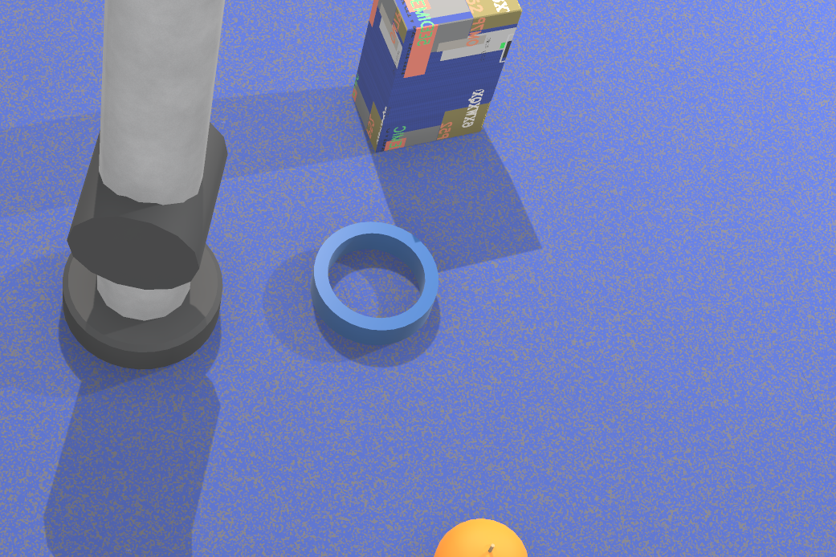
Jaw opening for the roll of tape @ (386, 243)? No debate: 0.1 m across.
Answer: 0.1 m
